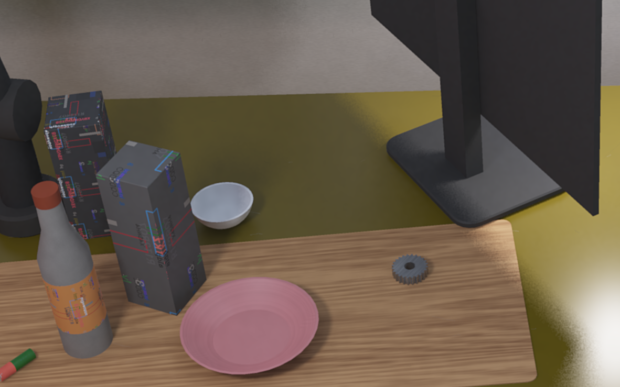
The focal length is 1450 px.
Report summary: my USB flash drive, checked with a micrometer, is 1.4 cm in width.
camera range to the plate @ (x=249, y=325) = 171 cm
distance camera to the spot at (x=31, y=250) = 187 cm
